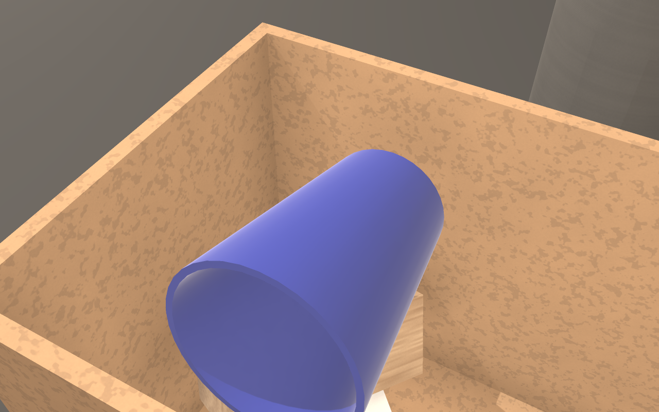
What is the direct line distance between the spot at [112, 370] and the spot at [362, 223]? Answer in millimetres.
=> 151
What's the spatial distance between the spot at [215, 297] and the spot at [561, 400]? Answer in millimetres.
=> 249
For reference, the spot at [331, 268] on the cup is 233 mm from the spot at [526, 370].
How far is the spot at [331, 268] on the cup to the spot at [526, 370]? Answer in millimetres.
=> 233
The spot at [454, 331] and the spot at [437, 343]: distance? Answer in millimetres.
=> 22
